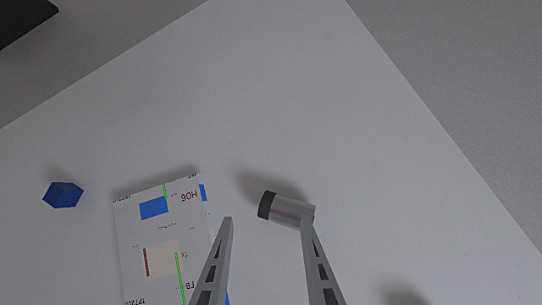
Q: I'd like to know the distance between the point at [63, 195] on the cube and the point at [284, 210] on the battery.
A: About 315 millimetres
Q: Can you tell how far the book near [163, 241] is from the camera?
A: About 271 millimetres
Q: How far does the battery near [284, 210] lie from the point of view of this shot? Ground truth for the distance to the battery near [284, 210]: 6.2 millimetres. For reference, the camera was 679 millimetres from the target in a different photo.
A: I think there's been a mix-up: it looks like 230 millimetres, not 6.2 millimetres.
